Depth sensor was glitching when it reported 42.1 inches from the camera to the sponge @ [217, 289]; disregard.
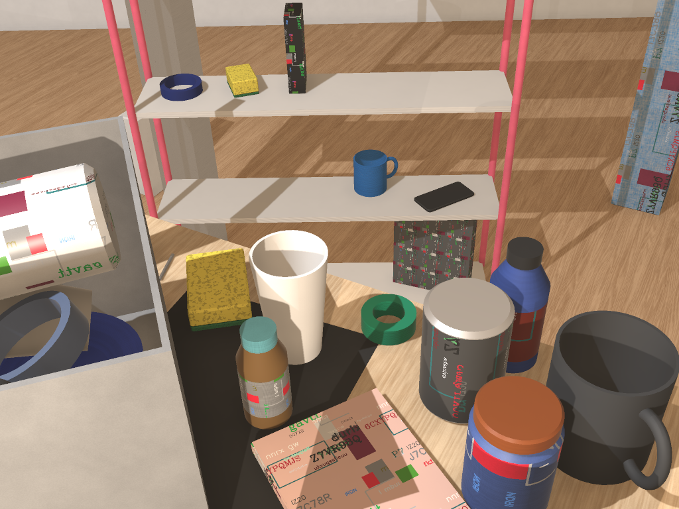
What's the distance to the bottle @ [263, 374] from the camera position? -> 24.5 inches.
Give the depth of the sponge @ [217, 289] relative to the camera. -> Its depth is about 30.4 inches.
